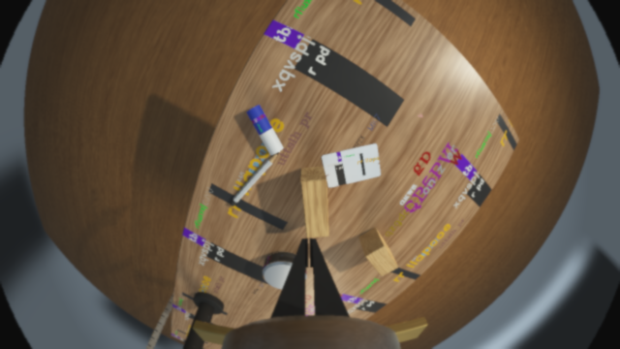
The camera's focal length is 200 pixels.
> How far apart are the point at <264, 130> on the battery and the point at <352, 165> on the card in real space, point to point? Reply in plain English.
Close to 13.8cm.
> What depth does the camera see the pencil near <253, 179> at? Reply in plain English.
Roughly 30.2cm.
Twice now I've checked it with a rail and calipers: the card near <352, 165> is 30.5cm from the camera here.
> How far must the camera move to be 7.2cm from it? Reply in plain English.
Going by the figure you gave, it's 23.3cm.
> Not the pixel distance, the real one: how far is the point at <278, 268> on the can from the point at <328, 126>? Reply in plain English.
25.6cm
